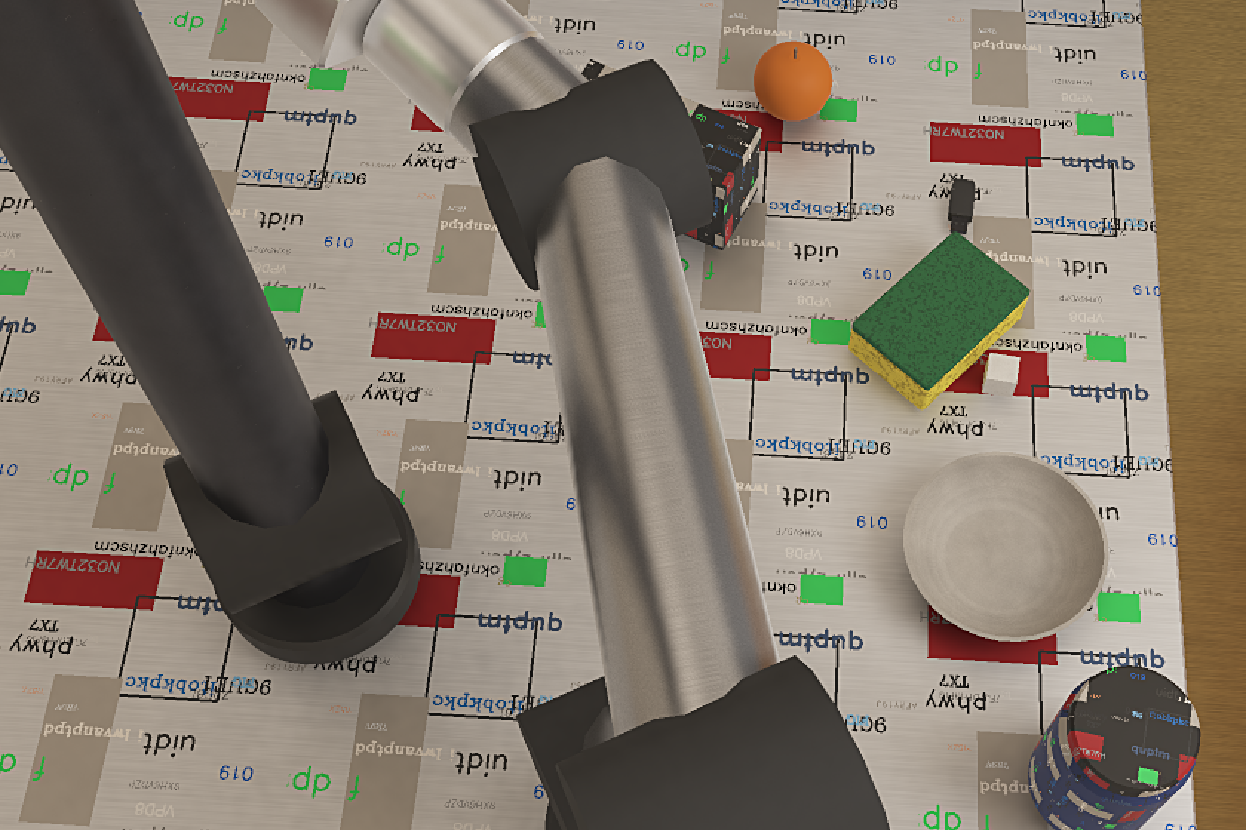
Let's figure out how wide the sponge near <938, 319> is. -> I'd put it at 8cm.
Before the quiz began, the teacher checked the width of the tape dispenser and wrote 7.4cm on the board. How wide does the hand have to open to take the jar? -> 8cm, roughly.
